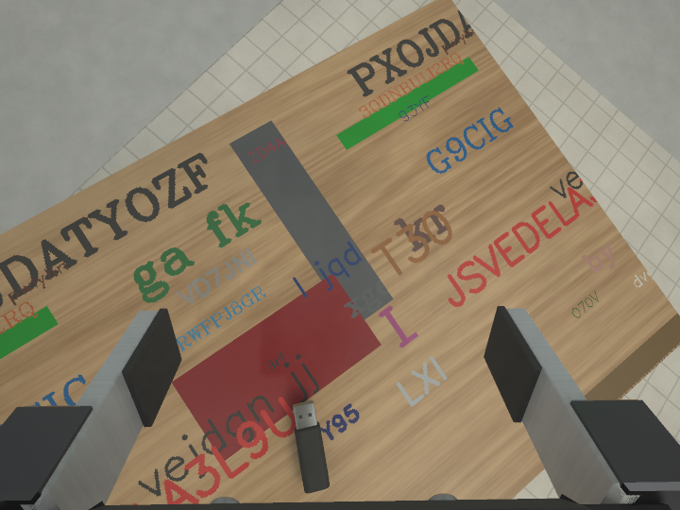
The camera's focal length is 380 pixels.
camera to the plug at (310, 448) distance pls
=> 0.187 meters
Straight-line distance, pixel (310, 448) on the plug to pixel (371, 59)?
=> 0.221 meters
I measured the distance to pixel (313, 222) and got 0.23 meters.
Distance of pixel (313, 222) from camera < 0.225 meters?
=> no
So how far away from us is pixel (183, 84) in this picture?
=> 1.118 meters
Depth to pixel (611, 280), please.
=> 0.252 meters
